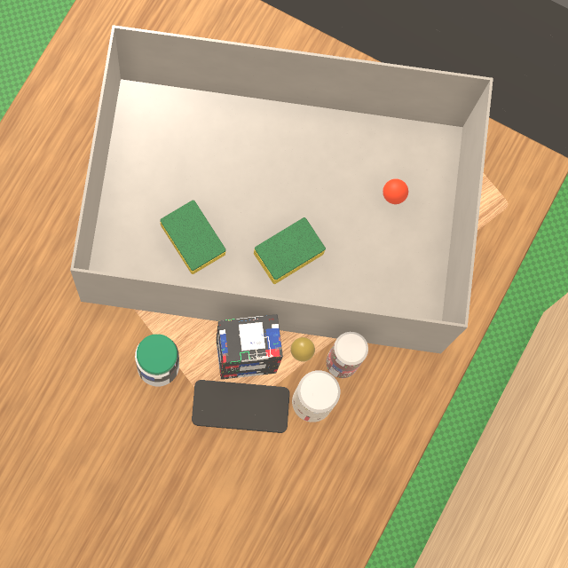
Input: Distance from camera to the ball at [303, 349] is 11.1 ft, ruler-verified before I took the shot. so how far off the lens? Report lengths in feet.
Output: 11.1 ft
